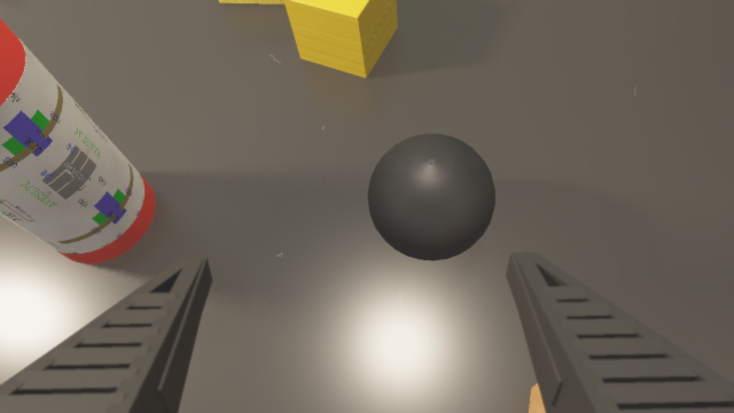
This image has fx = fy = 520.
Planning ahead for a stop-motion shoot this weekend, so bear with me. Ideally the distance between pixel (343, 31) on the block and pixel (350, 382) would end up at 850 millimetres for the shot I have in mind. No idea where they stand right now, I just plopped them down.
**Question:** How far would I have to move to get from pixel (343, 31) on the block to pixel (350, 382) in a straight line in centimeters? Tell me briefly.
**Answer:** Roughly 21.4 centimetres in a straight line.

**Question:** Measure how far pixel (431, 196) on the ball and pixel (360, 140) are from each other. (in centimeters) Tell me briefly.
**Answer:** Around 11 centimetres, point to point.

